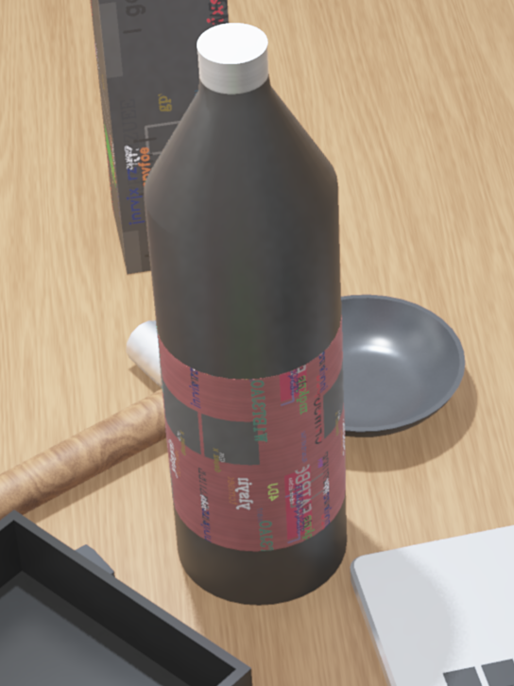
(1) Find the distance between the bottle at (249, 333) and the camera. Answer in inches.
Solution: 40.9
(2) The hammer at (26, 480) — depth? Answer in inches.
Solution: 47.3
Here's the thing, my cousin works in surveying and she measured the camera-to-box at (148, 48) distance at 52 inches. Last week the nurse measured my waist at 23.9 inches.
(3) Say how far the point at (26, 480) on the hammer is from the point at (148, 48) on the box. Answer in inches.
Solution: 10.2
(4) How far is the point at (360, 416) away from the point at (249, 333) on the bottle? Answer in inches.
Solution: 9.4
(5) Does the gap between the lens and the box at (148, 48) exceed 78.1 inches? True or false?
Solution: false
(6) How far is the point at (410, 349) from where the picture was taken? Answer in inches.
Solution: 53.3
